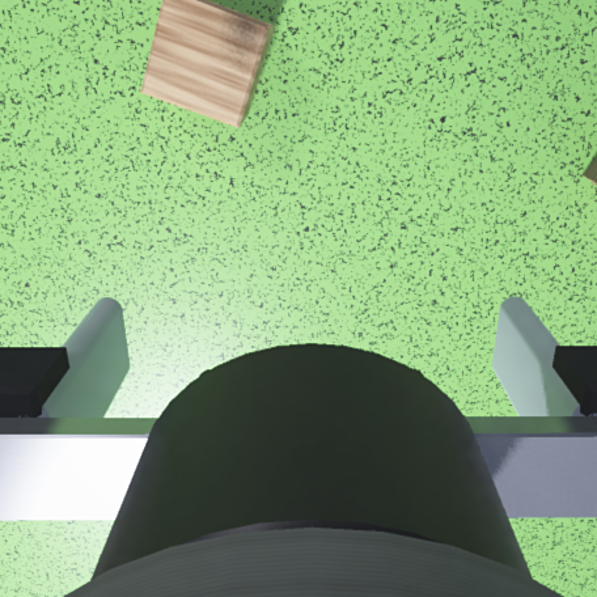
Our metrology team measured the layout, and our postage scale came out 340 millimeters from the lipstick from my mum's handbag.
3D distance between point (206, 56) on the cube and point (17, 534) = 300 millimeters.
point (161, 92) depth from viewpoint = 217 millimeters.
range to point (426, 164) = 264 millimeters.
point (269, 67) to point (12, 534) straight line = 304 millimeters.
